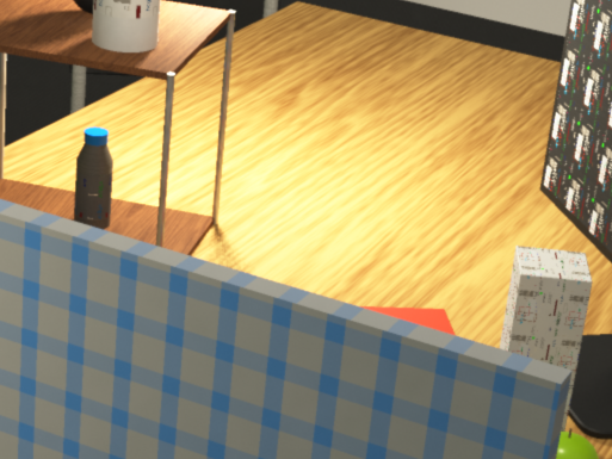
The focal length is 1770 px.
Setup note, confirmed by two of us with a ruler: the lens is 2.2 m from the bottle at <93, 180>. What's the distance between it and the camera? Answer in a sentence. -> The bottle at <93, 180> has a depth from the camera of 2.2 m.
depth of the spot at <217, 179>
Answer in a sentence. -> Measured from the camera, the spot at <217, 179> is 2.28 m away.
